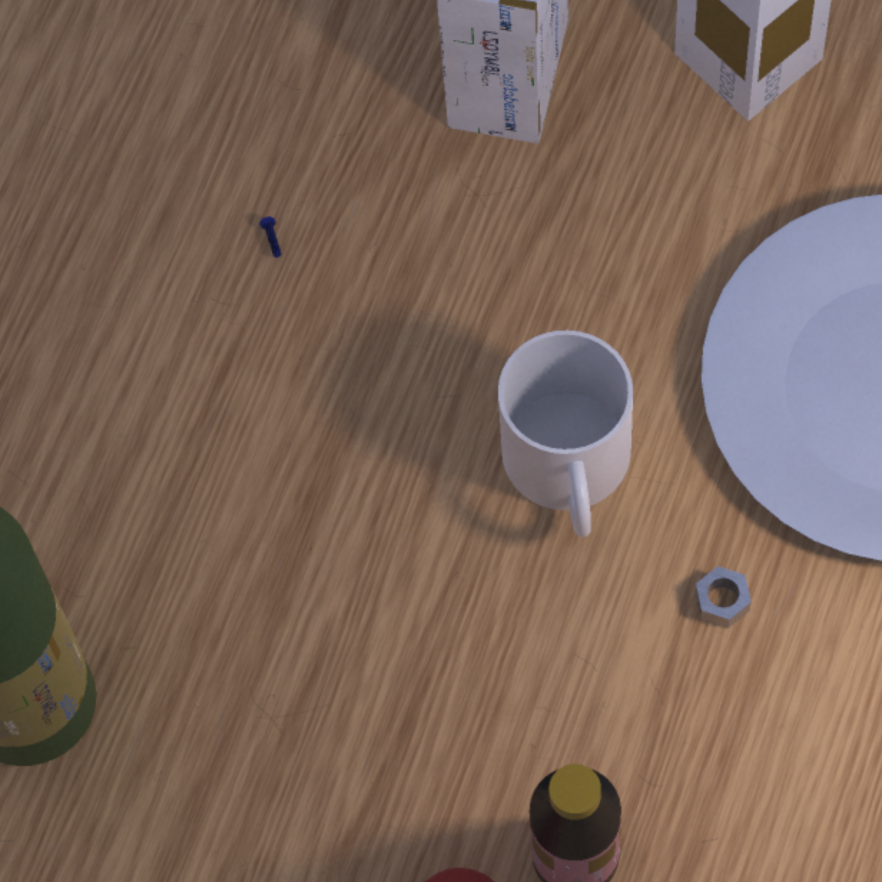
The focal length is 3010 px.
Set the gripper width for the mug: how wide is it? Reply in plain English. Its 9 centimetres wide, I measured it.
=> For the mug, the width is 9 centimetres.
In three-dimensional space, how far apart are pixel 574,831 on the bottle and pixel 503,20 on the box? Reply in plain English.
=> The direct distance between pixel 574,831 on the bottle and pixel 503,20 on the box works out to 58 centimetres.
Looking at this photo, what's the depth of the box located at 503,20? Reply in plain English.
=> Along the camera's viewing axis, the box located at 503,20 is 212 centimetres out.
